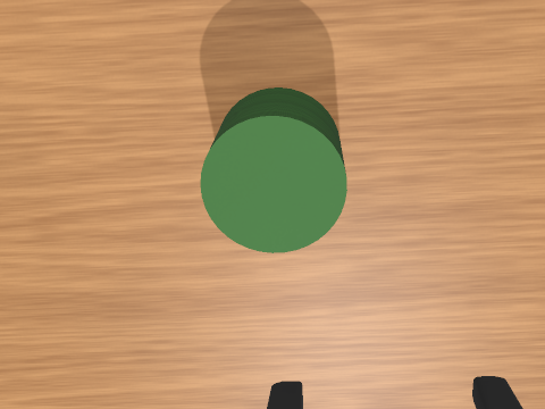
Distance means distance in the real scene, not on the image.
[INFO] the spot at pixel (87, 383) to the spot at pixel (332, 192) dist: 130 millimeters.
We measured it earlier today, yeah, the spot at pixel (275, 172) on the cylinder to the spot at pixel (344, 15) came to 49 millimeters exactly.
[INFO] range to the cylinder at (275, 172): 150 millimeters.
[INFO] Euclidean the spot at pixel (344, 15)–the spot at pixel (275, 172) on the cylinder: 49 millimeters.
